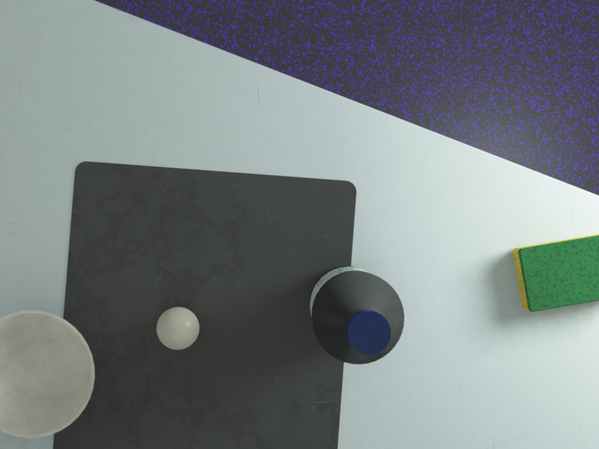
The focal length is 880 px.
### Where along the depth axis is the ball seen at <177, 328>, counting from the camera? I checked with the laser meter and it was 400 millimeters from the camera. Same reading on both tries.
400 millimeters.

